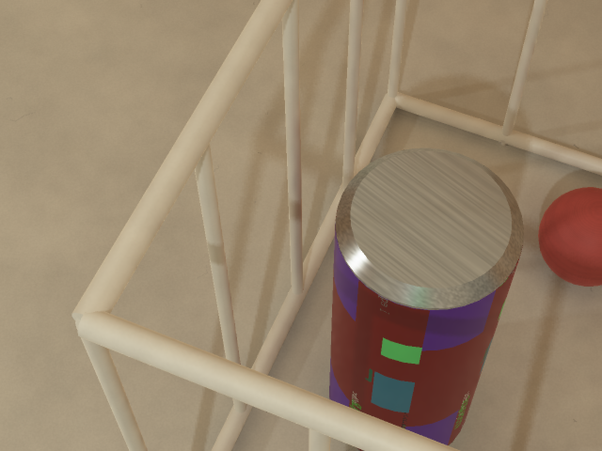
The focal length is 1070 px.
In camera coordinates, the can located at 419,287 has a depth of 284 millimetres.
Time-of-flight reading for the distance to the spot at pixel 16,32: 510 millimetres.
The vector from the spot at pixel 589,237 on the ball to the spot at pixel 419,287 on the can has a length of 145 millimetres.
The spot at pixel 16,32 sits 510 millimetres from the camera.
